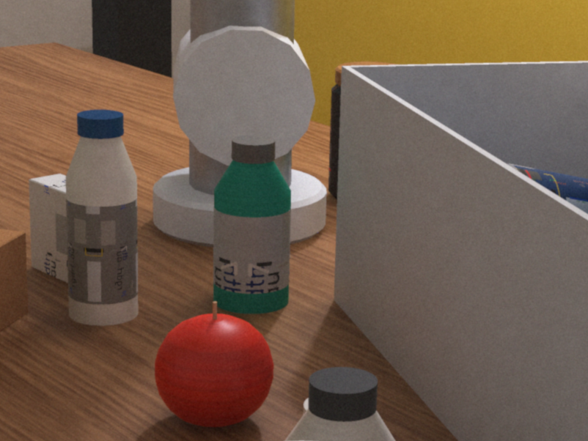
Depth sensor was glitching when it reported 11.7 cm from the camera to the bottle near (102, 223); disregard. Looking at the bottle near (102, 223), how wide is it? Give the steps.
Distance from the camera: about 95.9 cm
Opposite edges: (66, 218), (136, 217)
Apparent span = sqrt((136 - 66)^2 + (218 - 217)^2) = 70 px
Focal length: about 1450 px
Physical span = distance from the camera * apparent span / focal length = 95.9 * 70 / 1450 = 4.6 cm
